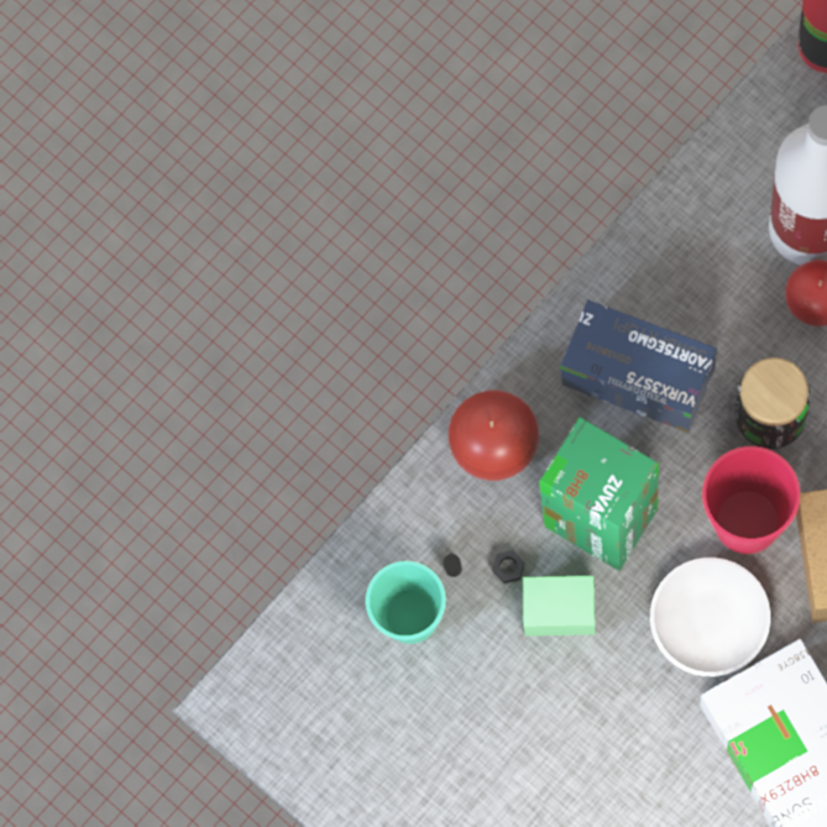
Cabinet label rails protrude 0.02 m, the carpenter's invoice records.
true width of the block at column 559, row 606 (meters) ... 0.06
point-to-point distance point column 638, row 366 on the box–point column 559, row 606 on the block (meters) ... 0.22
